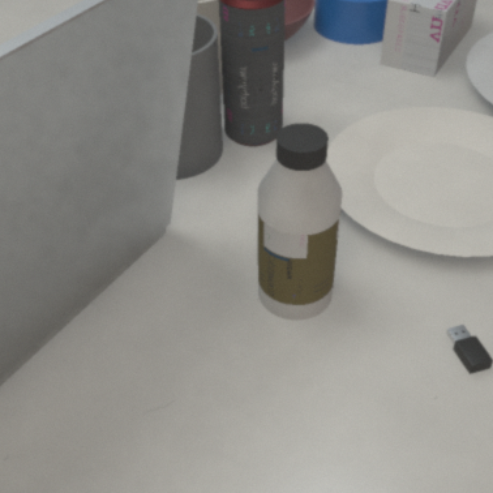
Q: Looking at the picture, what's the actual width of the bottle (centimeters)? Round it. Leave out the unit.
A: 5
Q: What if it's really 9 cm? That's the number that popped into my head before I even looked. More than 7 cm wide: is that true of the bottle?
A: No
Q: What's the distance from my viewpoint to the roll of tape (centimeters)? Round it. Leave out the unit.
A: 73
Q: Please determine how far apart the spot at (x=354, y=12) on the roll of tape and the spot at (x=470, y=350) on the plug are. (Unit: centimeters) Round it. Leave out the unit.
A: 43
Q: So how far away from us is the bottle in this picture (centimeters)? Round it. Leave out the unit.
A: 41
